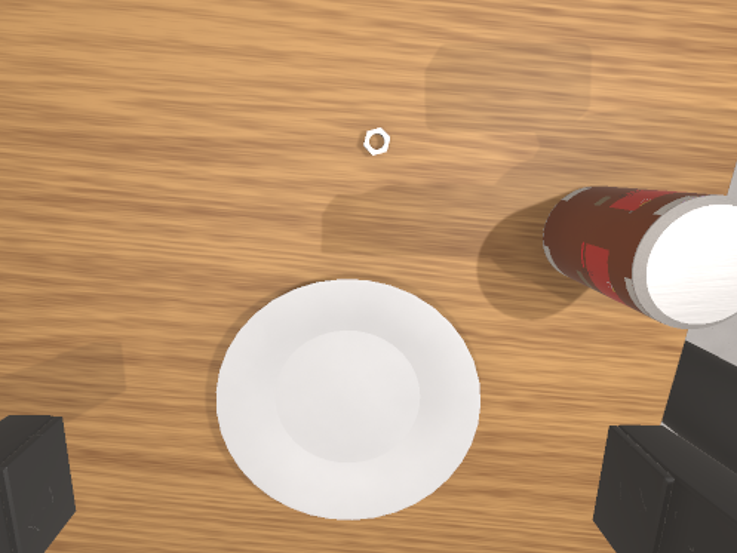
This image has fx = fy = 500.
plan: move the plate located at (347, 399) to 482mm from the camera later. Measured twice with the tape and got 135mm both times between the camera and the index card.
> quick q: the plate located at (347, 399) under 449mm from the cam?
yep
